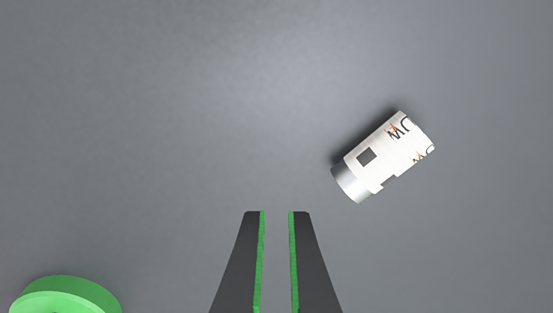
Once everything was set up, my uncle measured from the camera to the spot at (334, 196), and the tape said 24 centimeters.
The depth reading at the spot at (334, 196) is 24 centimeters.
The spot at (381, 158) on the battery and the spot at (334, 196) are 6.1 centimeters apart.
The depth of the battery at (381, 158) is 19.1 centimeters.
